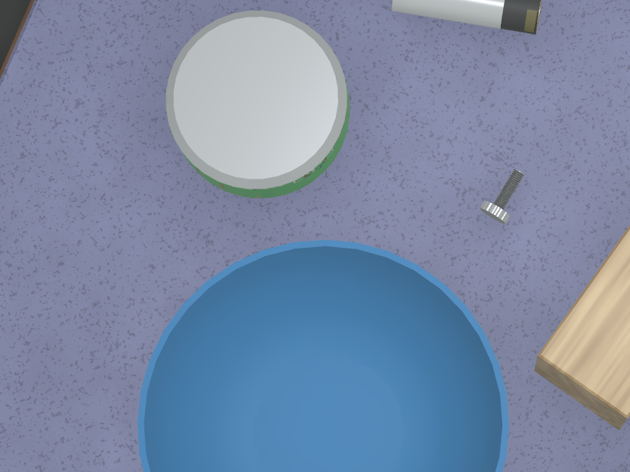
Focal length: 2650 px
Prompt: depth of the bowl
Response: The bowl sits 1.25 metres from the camera.

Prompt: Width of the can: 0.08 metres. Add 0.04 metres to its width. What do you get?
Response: That comes to 0.12 metres.

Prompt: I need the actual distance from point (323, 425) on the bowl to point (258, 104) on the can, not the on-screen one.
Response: As the crow flies, point (323, 425) on the bowl to point (258, 104) on the can is 0.15 metres.

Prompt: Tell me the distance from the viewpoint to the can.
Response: The can has a depth from the camera of 1.17 metres.

